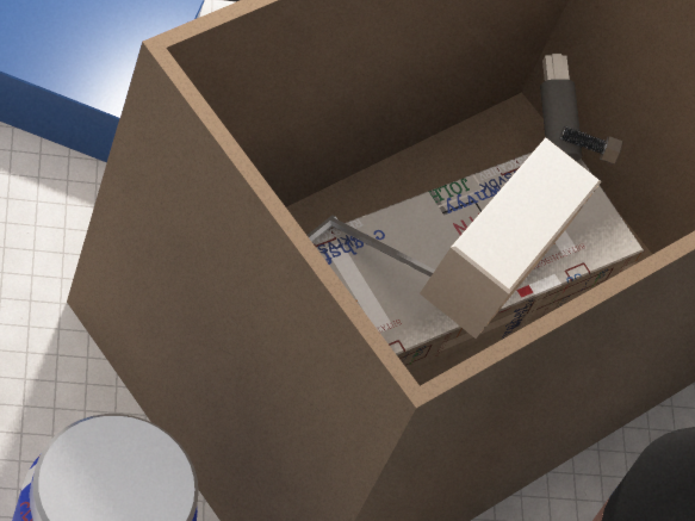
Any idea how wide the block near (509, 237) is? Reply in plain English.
Roughly 0.034m.
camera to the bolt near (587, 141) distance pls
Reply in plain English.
It's roughly 1.22m from the lens.
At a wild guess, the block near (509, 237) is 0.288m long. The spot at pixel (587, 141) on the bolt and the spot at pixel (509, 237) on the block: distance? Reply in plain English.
Approximately 0.154m.
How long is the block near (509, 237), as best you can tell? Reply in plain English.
About 0.093m, I think.
